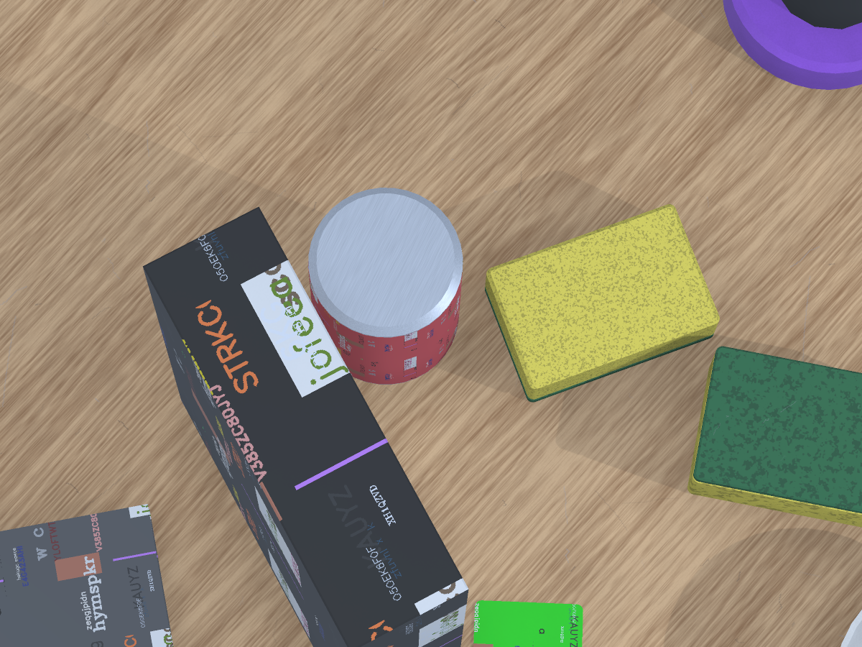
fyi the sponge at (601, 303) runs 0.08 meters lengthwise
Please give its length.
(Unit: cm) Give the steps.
Physical span = 8.0 cm (from the question)
Answer: 8.0 cm
